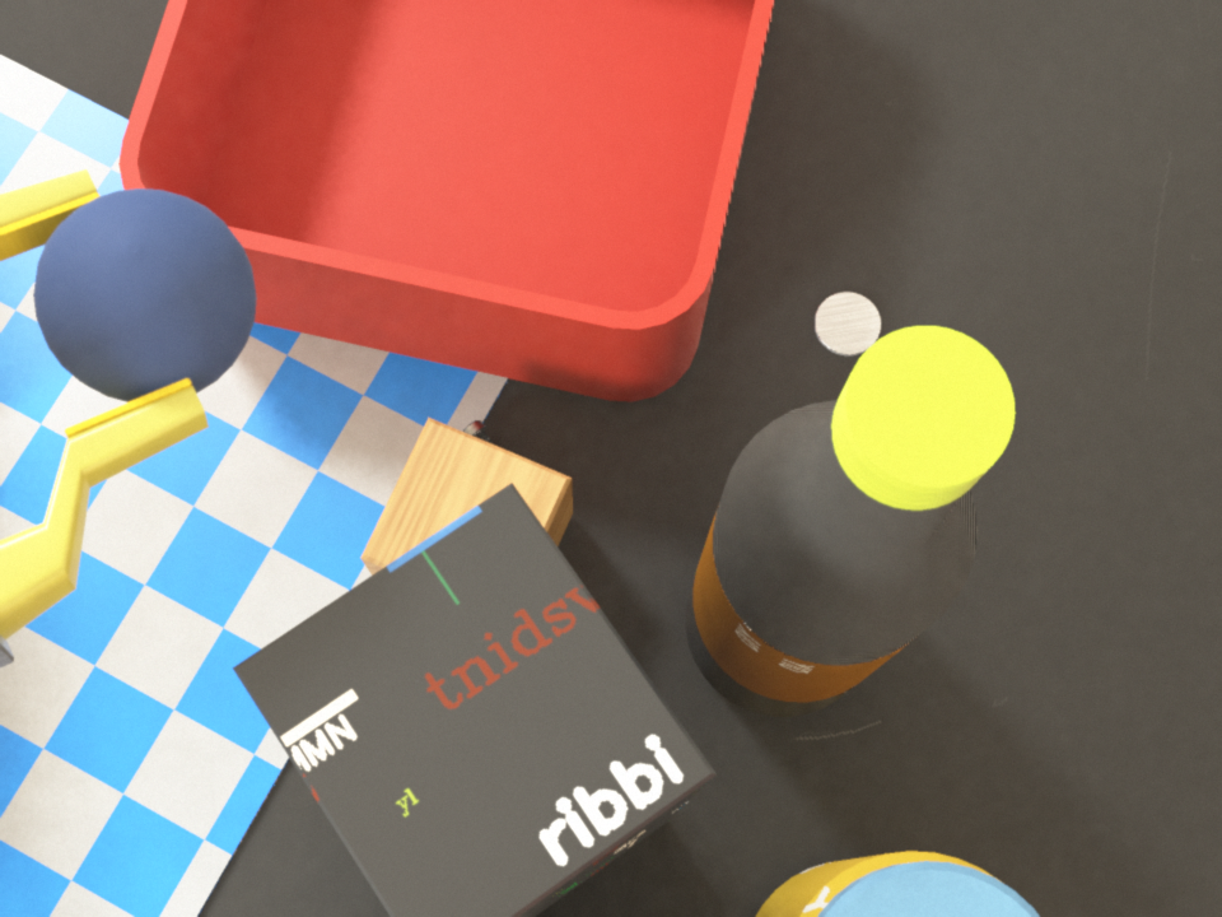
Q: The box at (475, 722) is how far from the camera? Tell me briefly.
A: About 30.9 cm from the camera.
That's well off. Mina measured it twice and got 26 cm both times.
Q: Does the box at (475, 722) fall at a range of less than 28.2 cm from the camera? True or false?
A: true
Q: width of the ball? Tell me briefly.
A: 3.3 cm
